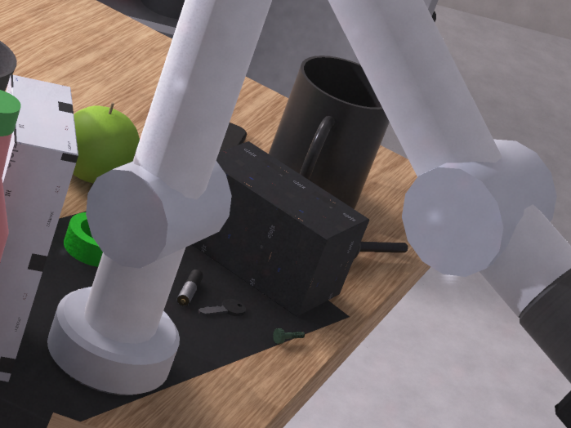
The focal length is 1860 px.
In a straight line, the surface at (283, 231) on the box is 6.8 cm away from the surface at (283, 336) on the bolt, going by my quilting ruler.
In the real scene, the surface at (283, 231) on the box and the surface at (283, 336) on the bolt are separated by 6.8 cm, point to point.
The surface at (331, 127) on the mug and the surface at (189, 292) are 17.3 cm apart.
